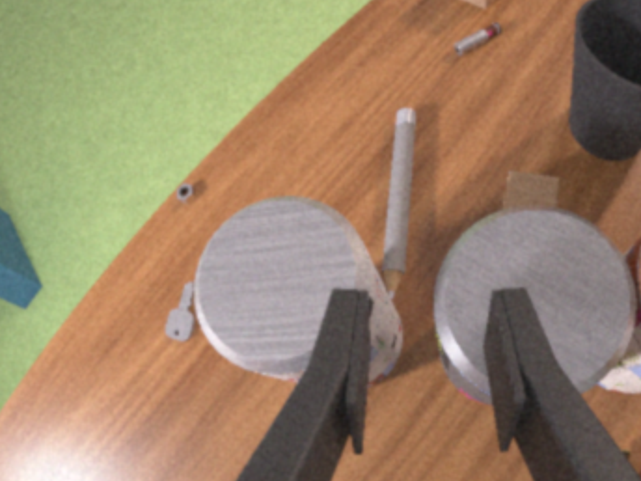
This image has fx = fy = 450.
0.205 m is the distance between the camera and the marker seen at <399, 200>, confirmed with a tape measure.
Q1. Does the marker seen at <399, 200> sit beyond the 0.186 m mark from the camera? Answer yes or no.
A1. yes

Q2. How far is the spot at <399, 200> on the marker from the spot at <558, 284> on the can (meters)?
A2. 0.108 m

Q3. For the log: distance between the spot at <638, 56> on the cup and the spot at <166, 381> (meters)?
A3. 0.289 m

